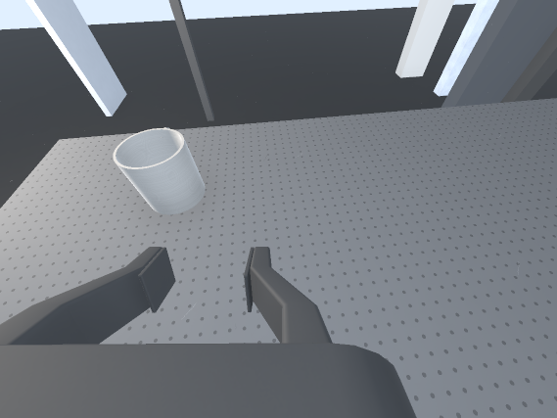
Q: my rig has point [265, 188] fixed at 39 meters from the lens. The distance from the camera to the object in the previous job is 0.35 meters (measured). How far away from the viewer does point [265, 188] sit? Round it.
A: That 39 meters doesn't fit this picture. I'd estimate 0.34 meters.
